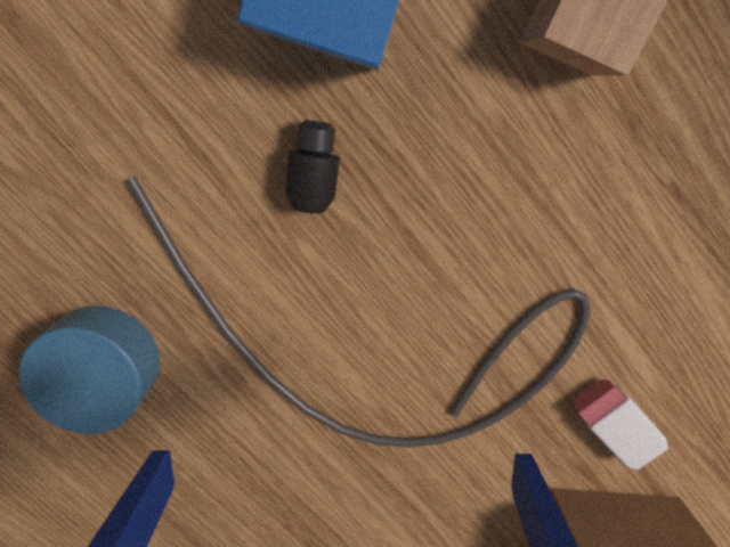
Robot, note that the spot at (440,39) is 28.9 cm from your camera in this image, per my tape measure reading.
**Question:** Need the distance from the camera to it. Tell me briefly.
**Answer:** It's 28.9 cm away.

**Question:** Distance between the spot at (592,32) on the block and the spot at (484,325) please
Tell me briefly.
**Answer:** I get 16.7 cm.

